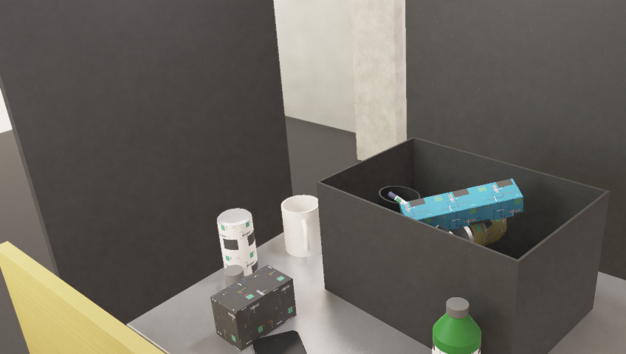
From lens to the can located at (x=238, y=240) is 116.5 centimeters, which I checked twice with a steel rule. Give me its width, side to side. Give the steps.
Distance from the camera = 116.5 cm (your figure)
Opposite edges: (221, 245), (254, 240)
Size in pixels = √((254 − 221)² + (245 − 240)²) = 33 px
Focal length ≈ 610 px
Physical size = distance from the camera × size in pixels / focal length = 116.5 × 33 / 610 = 6.3 cm
